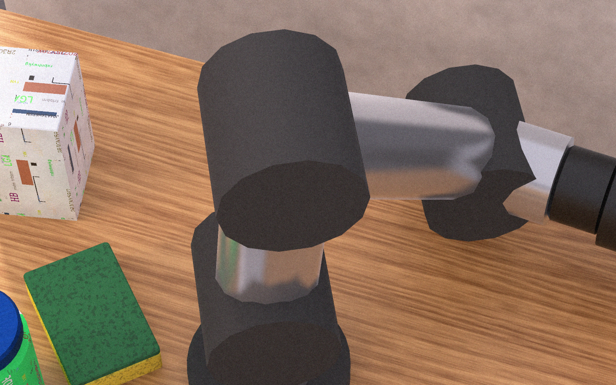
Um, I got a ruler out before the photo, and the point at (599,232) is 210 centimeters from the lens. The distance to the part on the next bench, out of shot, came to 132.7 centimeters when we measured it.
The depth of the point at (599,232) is 210 centimeters.
